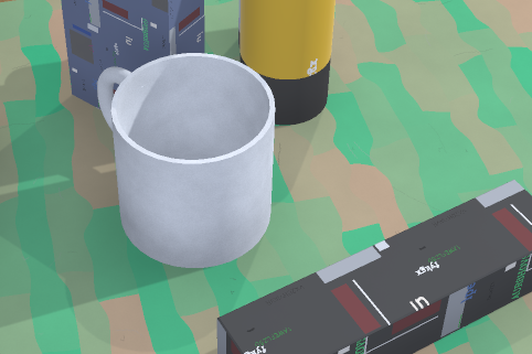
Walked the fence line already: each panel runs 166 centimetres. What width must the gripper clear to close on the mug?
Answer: 8.9 centimetres
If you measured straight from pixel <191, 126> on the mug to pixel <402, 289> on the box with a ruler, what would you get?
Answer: 17.5 centimetres
